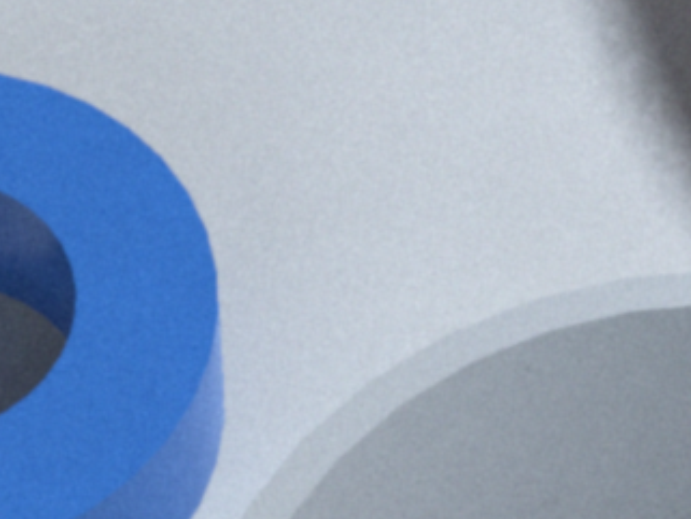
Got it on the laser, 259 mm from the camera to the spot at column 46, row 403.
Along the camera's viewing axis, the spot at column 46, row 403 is 259 mm out.
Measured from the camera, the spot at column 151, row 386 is 260 mm away.
